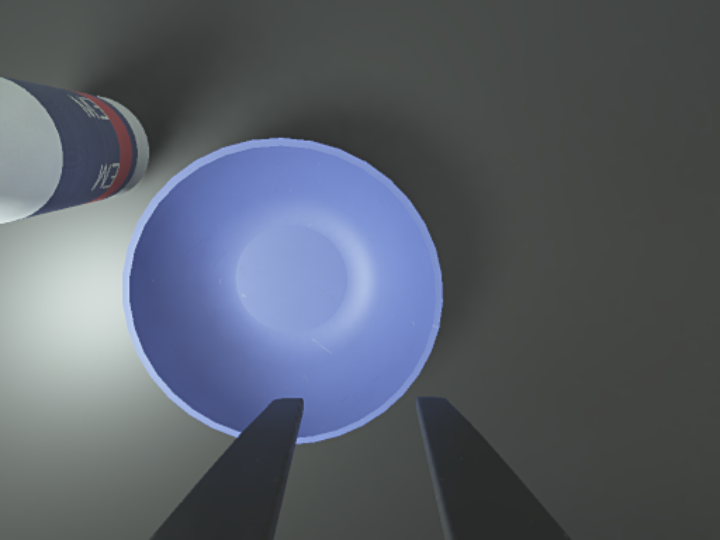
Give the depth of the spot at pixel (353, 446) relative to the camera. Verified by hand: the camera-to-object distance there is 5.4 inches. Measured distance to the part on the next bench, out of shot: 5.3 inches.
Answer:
5.4 inches from the camera.
